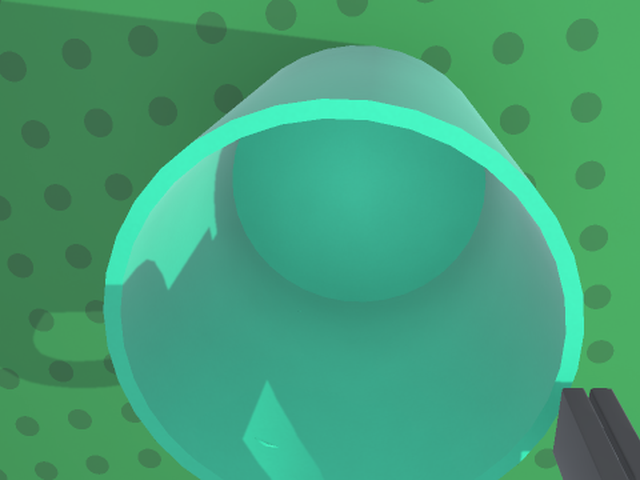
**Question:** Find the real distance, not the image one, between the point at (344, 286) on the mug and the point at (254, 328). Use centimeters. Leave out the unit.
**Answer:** 4.5

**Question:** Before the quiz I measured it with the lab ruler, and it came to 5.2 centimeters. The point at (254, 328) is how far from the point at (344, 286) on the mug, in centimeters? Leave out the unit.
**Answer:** 5.2

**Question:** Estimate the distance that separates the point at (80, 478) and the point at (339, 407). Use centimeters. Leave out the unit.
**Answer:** 16.7

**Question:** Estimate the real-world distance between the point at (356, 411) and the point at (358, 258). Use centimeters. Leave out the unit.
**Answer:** 7.1

